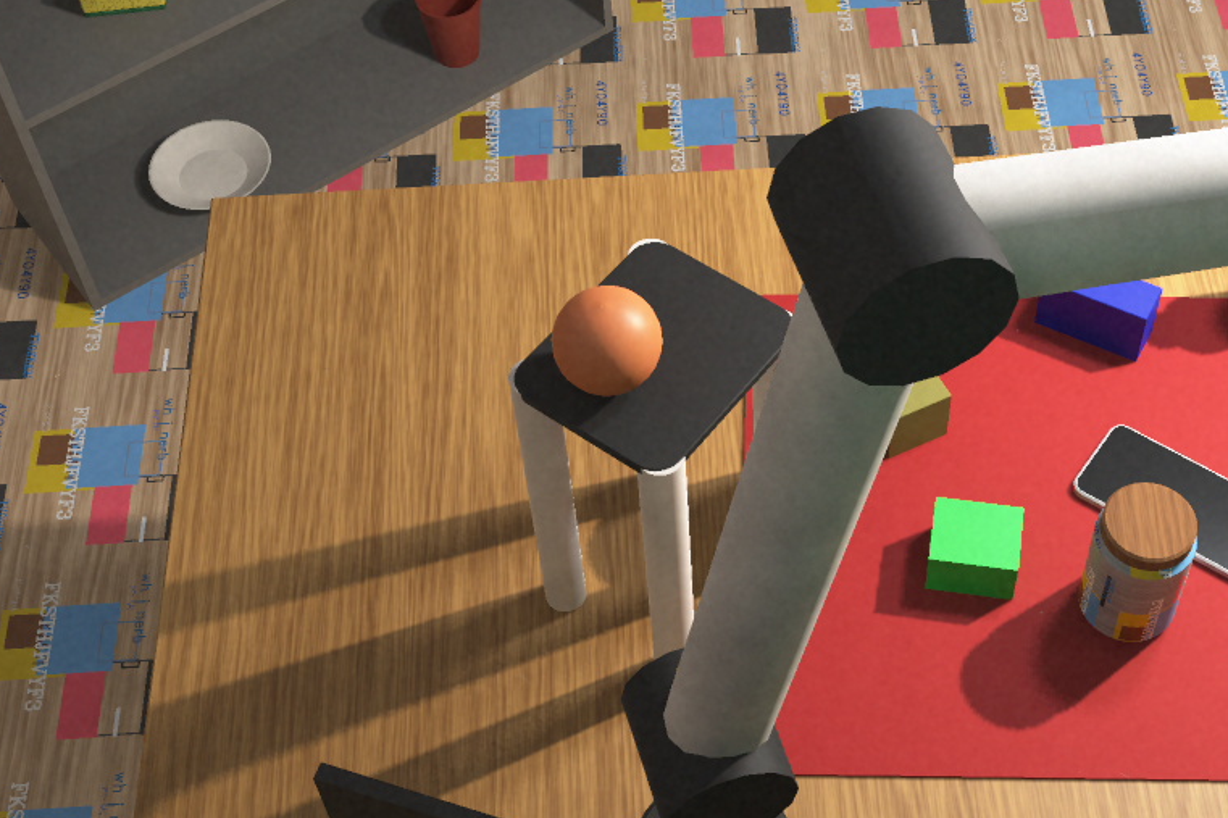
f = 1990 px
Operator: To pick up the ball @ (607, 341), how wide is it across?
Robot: 6.4 centimetres
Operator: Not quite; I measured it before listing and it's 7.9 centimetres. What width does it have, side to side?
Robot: 7.9 centimetres
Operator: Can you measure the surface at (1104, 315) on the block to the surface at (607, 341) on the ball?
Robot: 63.6 centimetres
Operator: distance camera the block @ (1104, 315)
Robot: 189.3 centimetres
